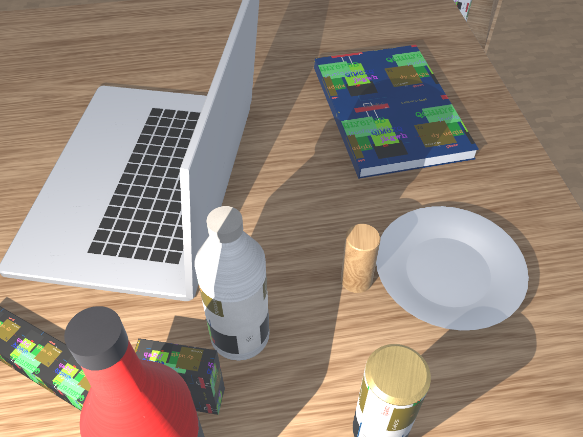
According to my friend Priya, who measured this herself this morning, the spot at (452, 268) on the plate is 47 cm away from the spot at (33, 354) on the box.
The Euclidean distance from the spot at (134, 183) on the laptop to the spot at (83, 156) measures 9 cm.
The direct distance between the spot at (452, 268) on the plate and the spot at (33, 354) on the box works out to 47 cm.
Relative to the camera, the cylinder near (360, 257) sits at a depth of 63 cm.
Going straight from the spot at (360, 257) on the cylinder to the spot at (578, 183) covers 141 cm.
